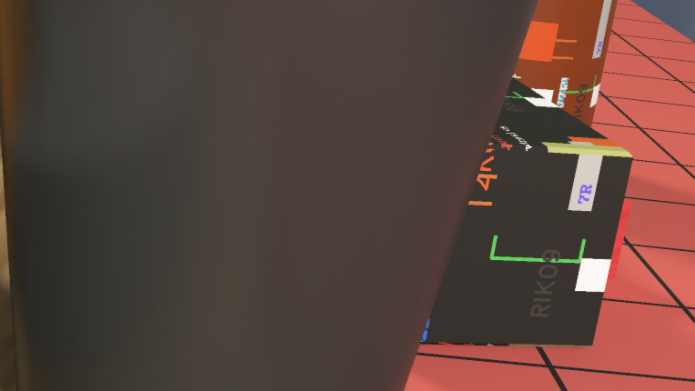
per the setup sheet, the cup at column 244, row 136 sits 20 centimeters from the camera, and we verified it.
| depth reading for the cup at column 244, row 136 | 20 centimeters. |
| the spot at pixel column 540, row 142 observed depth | 29 centimeters. |
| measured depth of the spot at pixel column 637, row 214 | 39.9 centimeters. |
